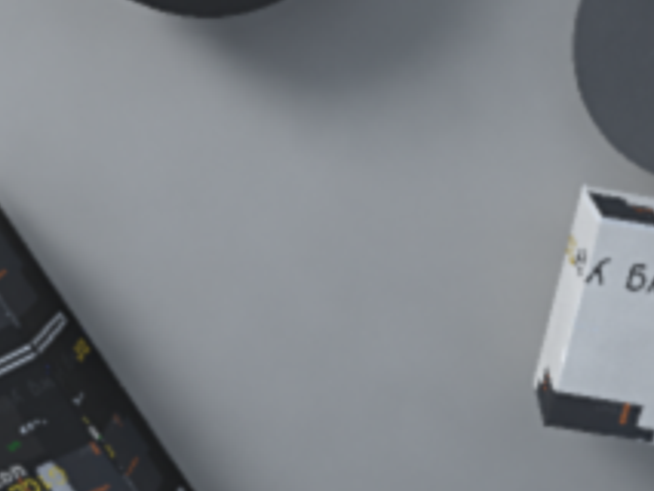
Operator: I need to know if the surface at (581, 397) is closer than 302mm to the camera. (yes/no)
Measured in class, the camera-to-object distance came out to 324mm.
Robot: No.
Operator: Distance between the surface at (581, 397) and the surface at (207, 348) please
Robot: 139mm.
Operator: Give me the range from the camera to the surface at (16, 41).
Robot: 339mm.
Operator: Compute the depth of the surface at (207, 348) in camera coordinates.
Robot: 369mm.
